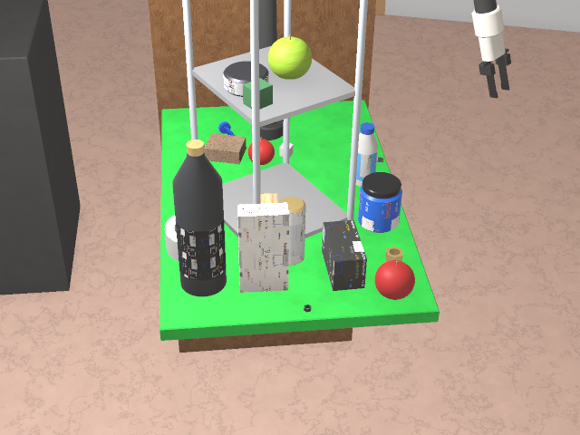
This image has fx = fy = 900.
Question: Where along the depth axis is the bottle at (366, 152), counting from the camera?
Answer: 1.94m

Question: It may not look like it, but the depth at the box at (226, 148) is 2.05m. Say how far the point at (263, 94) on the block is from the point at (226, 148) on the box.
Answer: 0.43m

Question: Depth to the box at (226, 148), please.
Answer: 2.05m

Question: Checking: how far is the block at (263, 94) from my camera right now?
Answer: 1.63m

